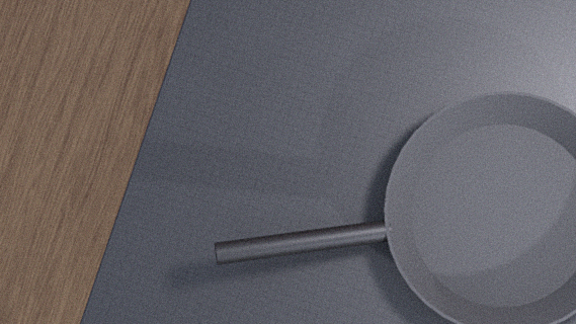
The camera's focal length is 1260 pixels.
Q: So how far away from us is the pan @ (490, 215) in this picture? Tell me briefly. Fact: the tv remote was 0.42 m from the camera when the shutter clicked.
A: I'd estimate 1.26 m.
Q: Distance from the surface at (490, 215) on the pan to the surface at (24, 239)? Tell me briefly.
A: roughly 1.17 m
